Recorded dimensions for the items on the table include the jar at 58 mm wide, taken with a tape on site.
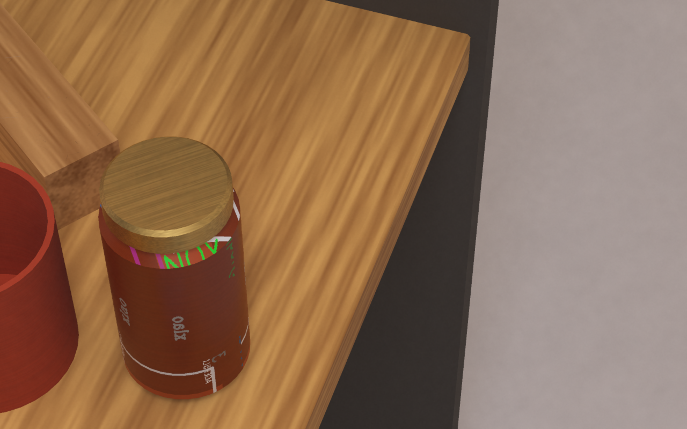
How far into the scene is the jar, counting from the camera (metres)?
0.68 meters.

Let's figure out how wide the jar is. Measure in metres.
0.058 meters.

